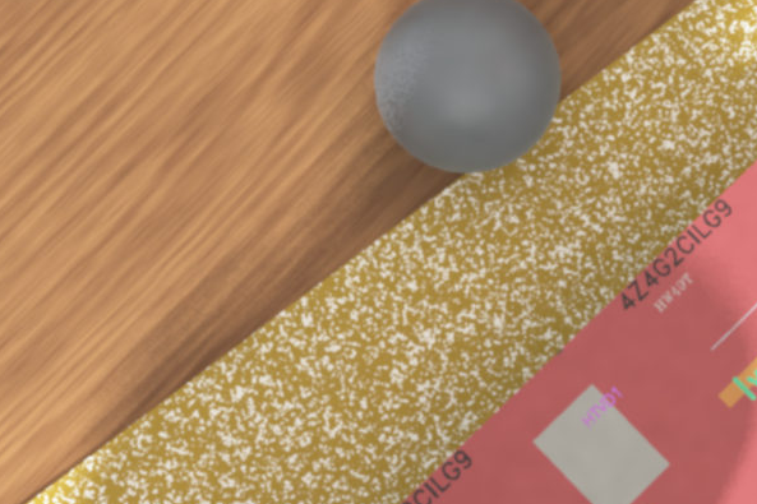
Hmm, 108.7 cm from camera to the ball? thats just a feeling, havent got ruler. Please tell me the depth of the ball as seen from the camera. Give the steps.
Physical size ≈ 5.5 cm
Endpoints: (401, 146), (533, 14)
Size in the image = √((533 − 401)² + (146 − 14)²) = 187 px
Focal length ≈ 2130 px
Depth = focal length × physical size ÷ size in the image = 2130 × 5.5 ÷ 187 = 62.6 cm
